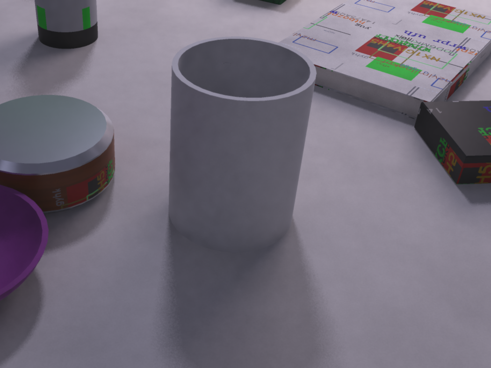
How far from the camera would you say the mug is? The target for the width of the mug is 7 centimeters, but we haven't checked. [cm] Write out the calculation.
True size ≈ 6.8 cm
Edges: (170, 133), (302, 155)
Apparent size = √((302 − 170)² + (155 − 133)²) = 134 px
Focal length ≈ 640 px
Distance from the camera = focal length × true size ÷ apparent size = 640 × 6.8 ÷ 134 = 32.5 cm
